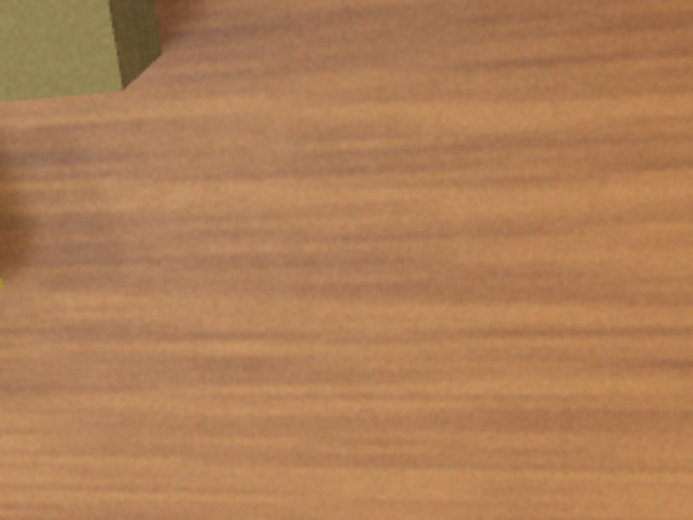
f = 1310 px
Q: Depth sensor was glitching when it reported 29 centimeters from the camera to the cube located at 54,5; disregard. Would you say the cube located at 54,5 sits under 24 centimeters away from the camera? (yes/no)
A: Yes.
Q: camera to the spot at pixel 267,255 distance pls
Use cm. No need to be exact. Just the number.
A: 25
